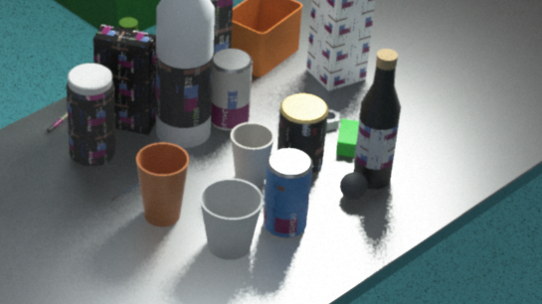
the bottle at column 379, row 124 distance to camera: 2.11 m
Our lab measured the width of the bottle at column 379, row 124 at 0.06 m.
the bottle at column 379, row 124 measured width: 0.06 m
